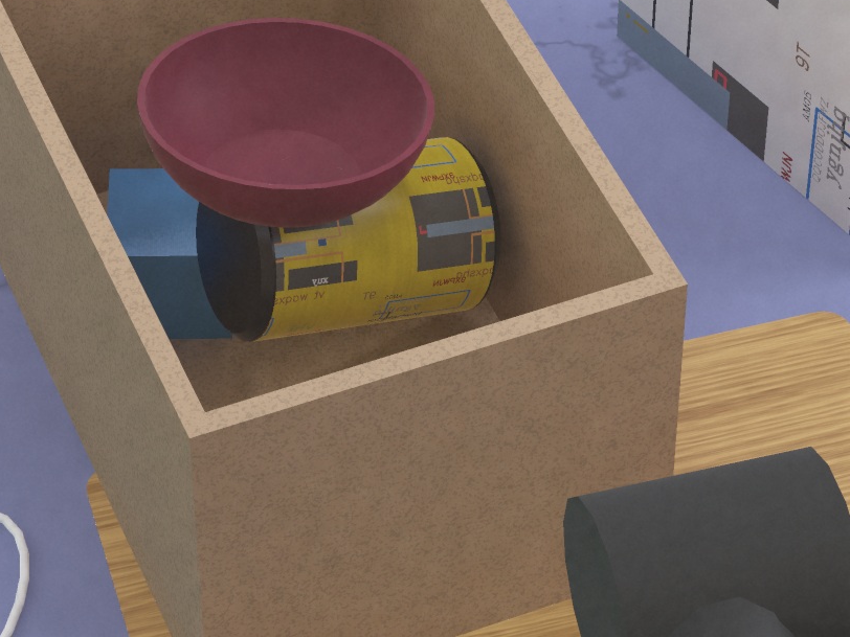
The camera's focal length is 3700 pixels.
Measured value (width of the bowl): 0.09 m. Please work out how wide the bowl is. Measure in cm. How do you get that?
Physical span = 9.0 cm (as stated)
There's nothing to calculate: the width is 9.0 cm.
